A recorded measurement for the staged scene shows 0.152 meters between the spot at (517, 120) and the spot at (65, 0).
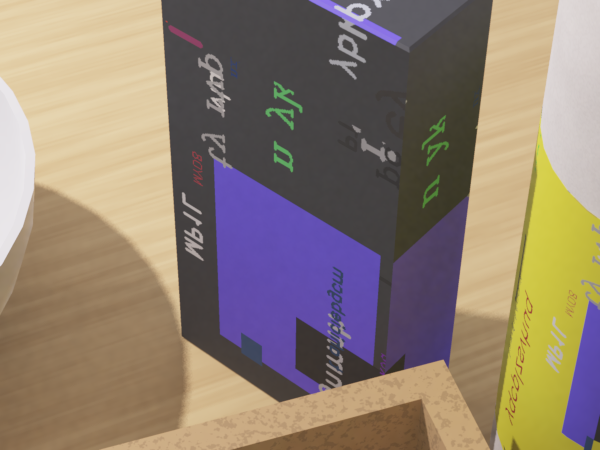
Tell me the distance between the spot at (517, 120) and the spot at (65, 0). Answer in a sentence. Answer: The answer is 0.152 meters.
